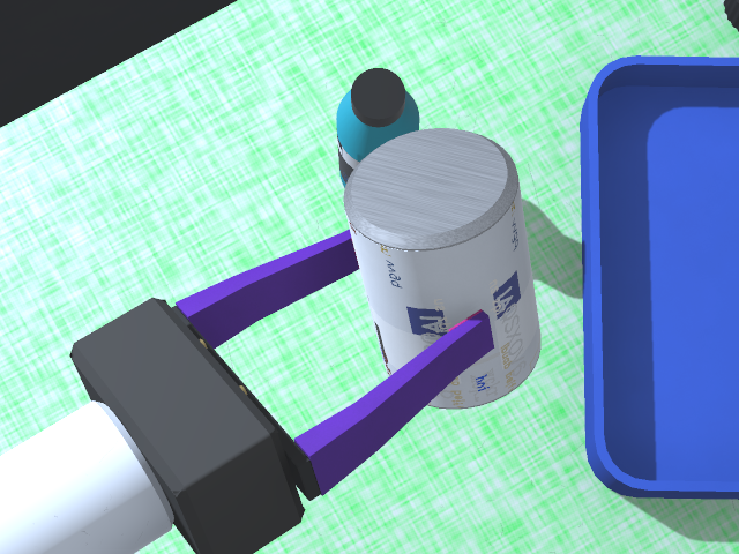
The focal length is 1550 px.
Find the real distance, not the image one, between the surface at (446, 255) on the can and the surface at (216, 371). around 0.104 m
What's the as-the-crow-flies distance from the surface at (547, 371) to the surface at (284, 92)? around 0.244 m
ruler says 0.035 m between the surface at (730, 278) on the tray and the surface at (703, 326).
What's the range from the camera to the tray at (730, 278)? around 0.954 m
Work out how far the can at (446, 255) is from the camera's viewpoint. around 0.625 m
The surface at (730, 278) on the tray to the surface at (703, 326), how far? 0.035 m
